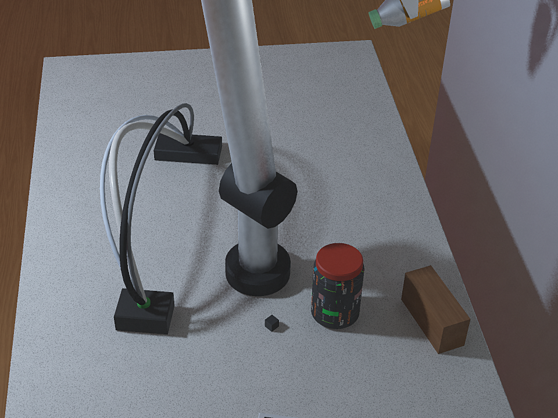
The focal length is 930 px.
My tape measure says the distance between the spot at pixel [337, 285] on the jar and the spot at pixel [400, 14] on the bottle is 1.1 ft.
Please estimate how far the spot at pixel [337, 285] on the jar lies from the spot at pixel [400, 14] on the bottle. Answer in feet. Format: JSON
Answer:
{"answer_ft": 1.1}
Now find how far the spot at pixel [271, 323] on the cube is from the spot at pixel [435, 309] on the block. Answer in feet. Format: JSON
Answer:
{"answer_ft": 0.6}
